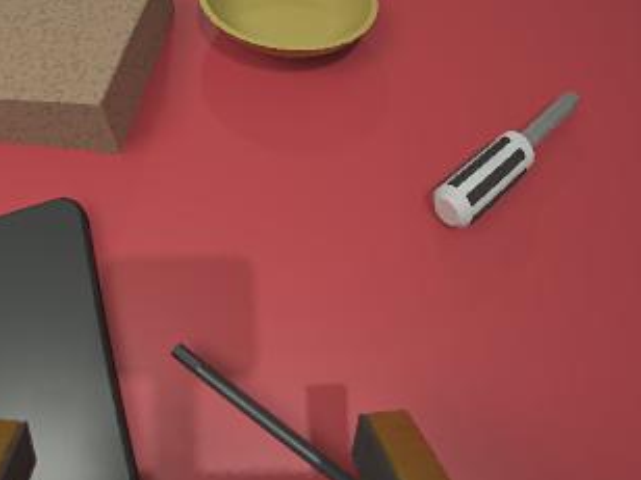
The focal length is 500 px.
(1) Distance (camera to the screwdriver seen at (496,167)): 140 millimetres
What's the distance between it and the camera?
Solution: 140 millimetres.
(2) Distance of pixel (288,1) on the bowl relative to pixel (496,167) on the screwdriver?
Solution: 96 millimetres.
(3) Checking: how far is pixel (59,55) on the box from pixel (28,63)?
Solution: 10 millimetres.
